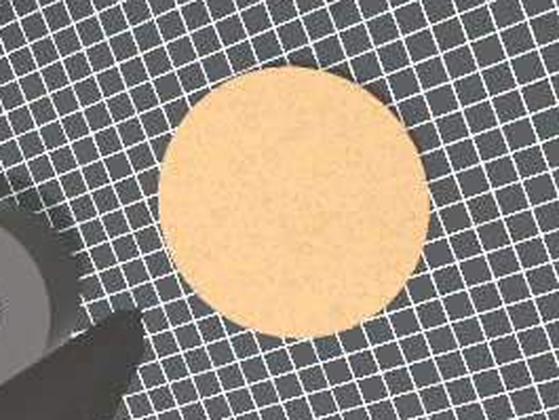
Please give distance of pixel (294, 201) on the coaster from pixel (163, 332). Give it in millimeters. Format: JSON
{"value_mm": 77}
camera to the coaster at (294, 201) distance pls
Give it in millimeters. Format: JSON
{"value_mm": 196}
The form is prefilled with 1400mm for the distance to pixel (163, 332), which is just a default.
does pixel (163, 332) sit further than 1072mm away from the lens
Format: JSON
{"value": false}
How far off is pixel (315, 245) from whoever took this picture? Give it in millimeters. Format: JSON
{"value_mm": 199}
